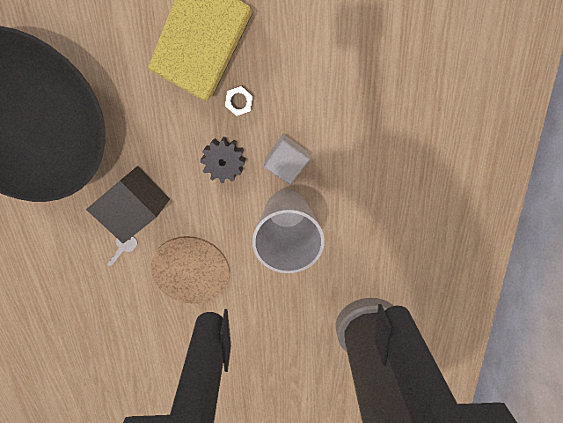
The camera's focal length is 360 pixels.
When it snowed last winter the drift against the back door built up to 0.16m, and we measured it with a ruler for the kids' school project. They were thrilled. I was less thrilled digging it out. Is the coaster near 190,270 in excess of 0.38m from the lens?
yes
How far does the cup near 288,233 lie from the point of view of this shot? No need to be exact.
0.43m
